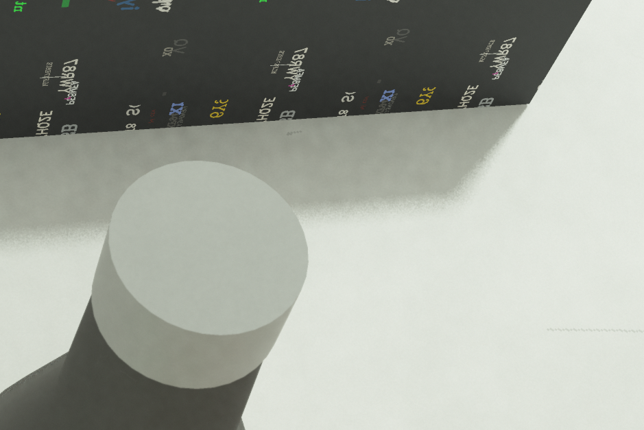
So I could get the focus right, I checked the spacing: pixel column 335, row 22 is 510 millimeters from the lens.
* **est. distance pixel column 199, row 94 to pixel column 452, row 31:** 80 millimeters
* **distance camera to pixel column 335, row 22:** 510 millimeters
